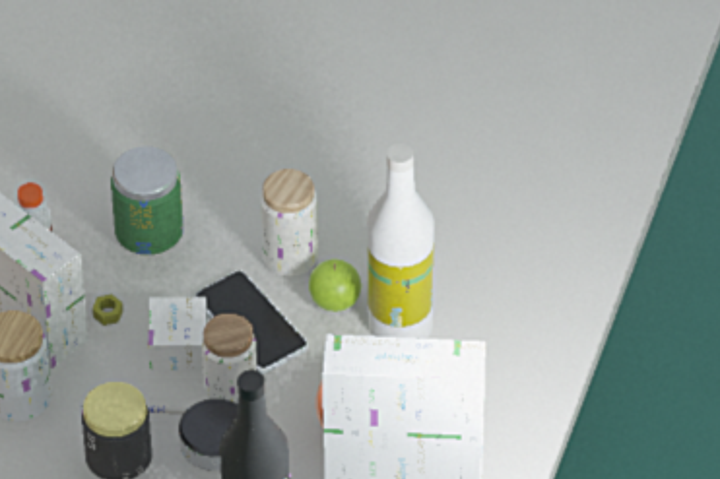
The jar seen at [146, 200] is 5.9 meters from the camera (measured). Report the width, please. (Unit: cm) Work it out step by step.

Depth = 590.0 cm (from the question)
Endpoints: (114, 203), (181, 197)
Size in pixels = √((181 - 114)² + (203 - 197)²) = 67 px
Focal length ≈ 4260 px
Physical size = depth × size in pixels / focal length = 590.0 × 67 / 4260 = 9.3 cm
